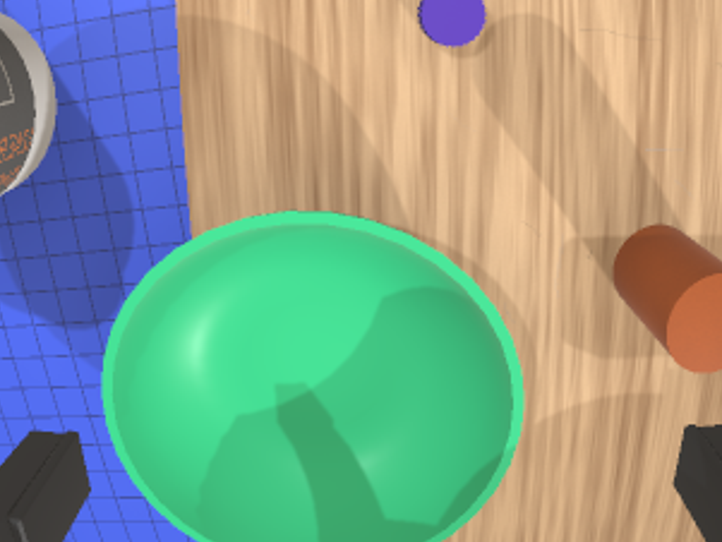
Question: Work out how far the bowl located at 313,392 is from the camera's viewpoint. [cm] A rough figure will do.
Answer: 22

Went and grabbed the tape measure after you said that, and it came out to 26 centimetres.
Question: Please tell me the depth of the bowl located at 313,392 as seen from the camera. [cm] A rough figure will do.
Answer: 26

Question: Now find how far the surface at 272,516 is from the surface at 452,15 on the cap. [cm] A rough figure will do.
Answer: 18

